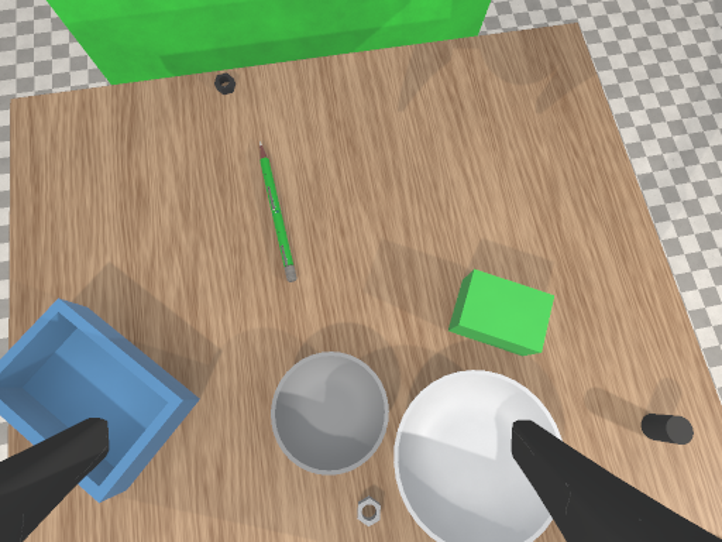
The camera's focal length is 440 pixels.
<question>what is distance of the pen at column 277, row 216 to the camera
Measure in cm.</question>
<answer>37.5</answer>
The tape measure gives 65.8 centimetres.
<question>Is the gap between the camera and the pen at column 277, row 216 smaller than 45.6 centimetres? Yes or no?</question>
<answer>no</answer>
